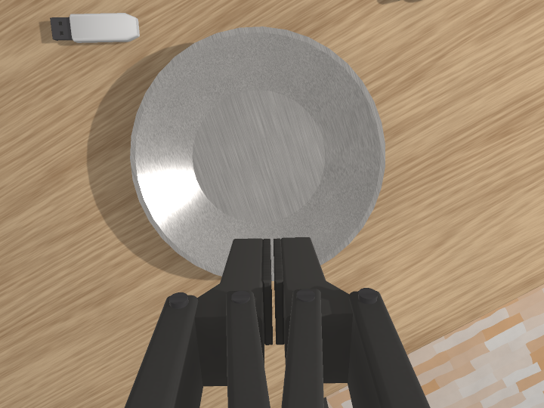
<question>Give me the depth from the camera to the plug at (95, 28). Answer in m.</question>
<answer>Around 0.245 m.</answer>
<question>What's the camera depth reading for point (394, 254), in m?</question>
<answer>Around 0.289 m.</answer>
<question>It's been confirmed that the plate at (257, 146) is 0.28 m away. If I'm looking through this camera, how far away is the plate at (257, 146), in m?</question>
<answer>0.28 m.</answer>
